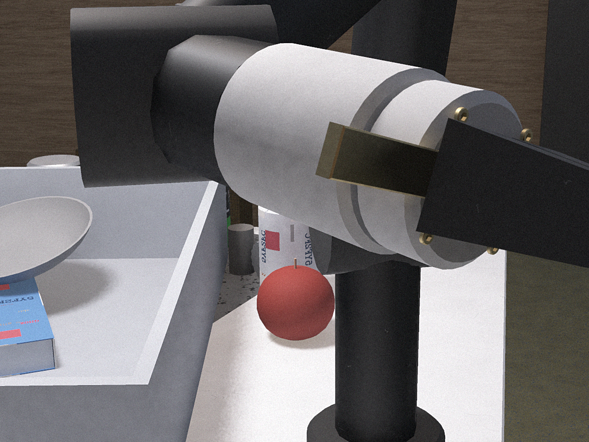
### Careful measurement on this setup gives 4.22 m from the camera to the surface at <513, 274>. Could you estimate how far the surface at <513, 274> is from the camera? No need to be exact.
4.22 m

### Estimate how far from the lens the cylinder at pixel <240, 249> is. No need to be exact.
About 1.36 m

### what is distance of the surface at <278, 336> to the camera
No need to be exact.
About 1.12 m

